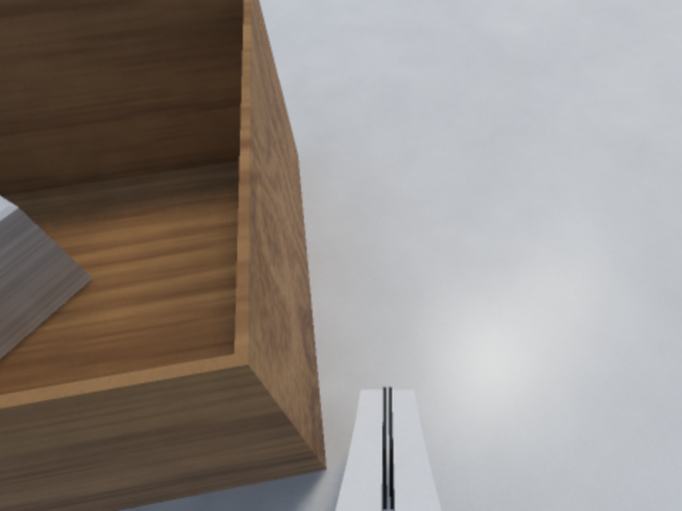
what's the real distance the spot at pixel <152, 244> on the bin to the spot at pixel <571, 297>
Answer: Around 17.2 cm.
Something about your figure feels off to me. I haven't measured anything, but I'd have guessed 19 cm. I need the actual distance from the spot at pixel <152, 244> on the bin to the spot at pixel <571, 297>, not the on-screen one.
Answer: I'd say 17.2 cm.
